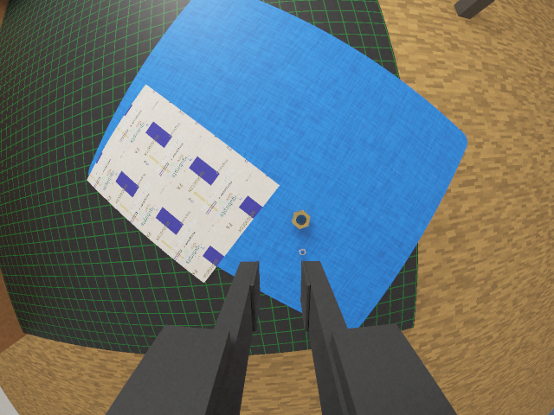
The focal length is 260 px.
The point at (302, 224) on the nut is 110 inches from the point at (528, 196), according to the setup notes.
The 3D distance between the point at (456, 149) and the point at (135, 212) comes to 31.4 inches.
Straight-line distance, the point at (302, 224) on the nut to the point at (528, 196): 110 inches.
